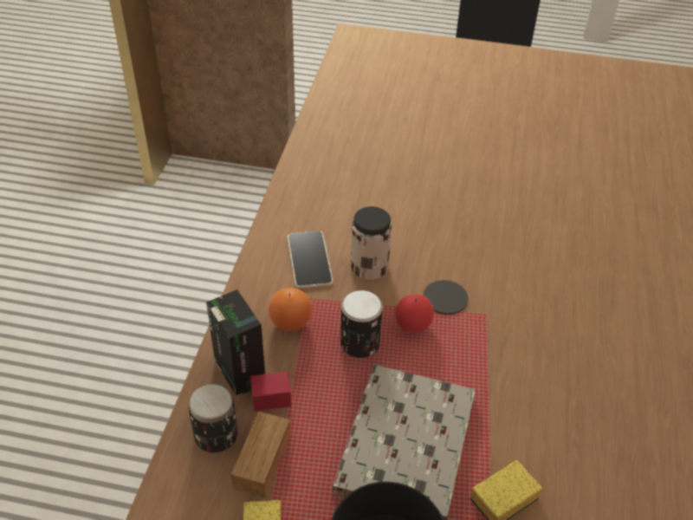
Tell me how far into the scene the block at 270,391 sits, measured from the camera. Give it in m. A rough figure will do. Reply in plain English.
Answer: Relative to the camera, the block at 270,391 sits at a depth of 1.4 m.
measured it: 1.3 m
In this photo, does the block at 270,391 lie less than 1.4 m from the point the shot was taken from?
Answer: yes
